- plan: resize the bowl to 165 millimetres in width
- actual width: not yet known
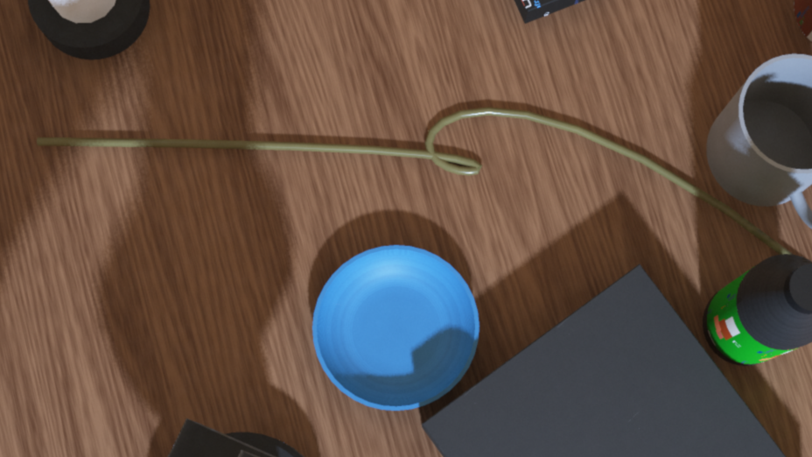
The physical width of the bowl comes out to 120 millimetres.
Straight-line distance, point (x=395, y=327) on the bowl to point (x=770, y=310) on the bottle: 279 millimetres.
